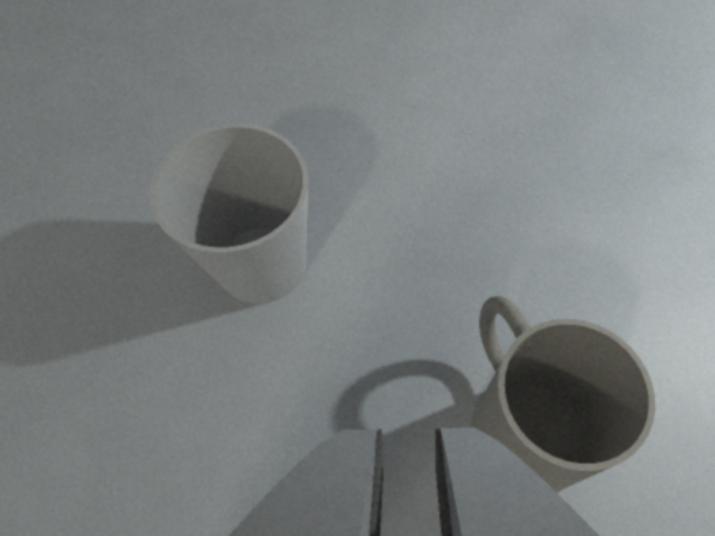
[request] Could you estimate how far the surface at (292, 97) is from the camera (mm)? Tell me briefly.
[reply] Its depth is about 501 mm.
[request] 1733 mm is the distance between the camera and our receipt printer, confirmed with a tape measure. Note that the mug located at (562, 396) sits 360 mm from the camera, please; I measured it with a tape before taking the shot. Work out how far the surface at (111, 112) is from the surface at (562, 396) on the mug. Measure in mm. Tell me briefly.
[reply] It comes to 424 mm.
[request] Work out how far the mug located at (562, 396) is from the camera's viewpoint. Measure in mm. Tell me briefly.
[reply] Depth: 360 mm.
